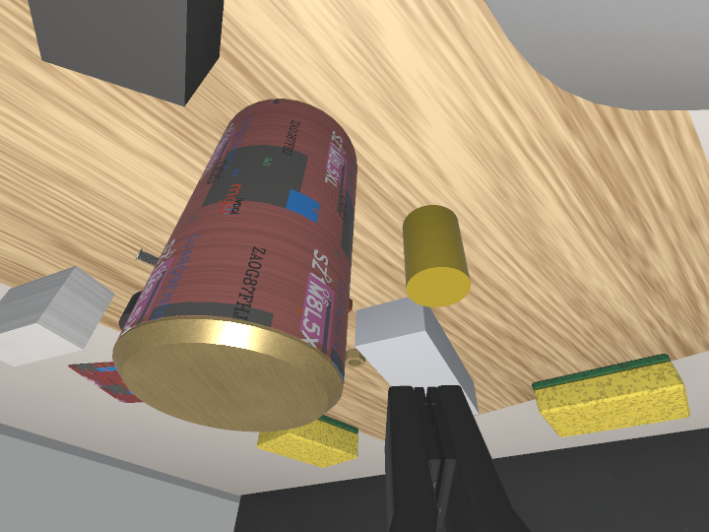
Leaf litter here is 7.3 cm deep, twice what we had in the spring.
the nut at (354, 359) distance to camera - 32.4 cm.
